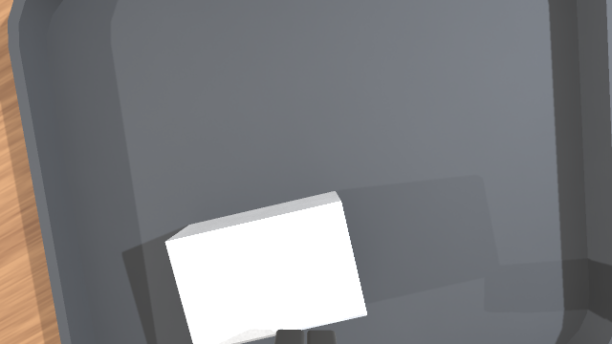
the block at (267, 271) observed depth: 10 cm
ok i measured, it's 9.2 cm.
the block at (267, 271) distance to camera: 9.2 cm
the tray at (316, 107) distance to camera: 11 cm
